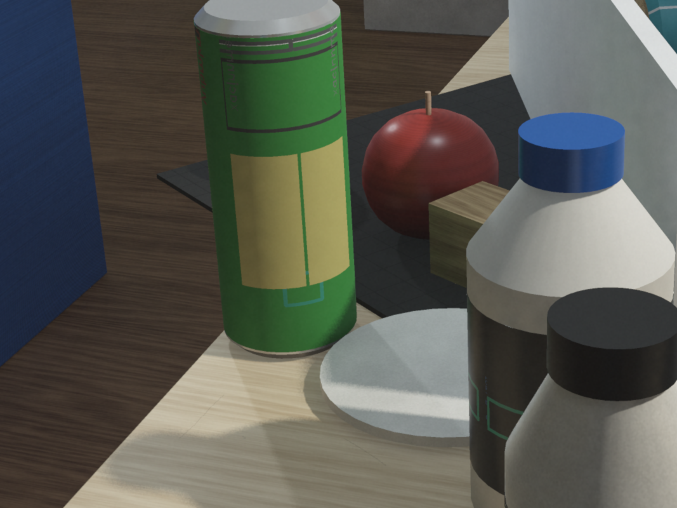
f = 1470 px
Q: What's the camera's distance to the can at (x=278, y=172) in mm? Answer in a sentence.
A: Relative to the camera, the can at (x=278, y=172) sits at a depth of 529 millimeters.
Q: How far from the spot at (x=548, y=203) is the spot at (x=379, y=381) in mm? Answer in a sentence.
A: In the real scene, the spot at (x=379, y=381) and the spot at (x=548, y=203) are separated by 141 millimeters, point to point.
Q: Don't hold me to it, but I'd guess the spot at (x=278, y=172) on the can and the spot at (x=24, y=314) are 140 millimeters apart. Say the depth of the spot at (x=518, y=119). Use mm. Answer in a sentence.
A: The camera sees the spot at (x=518, y=119) at a depth of 785 millimeters.
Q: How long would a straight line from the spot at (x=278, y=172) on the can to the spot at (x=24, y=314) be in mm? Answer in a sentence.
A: The Euclidean distance from the spot at (x=278, y=172) on the can to the spot at (x=24, y=314) measures 1613 millimeters.
